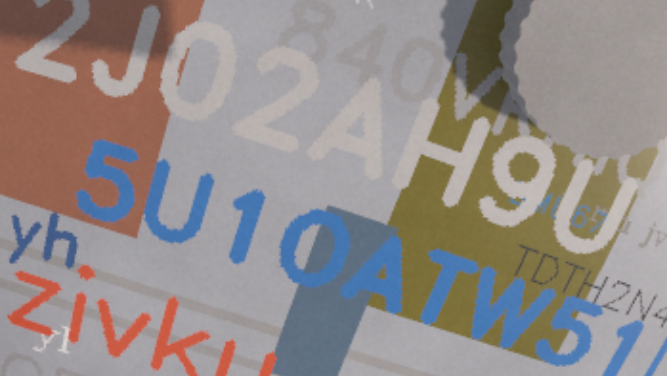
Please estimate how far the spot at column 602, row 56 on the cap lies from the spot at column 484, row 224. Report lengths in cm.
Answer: Around 5.7 centimeters
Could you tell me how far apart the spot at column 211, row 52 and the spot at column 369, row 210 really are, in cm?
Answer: Around 5.8 centimeters
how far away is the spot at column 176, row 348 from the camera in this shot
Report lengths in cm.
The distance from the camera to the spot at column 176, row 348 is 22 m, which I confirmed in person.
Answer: About 21.8 centimeters, going by the photo. Is 22 m a typo?
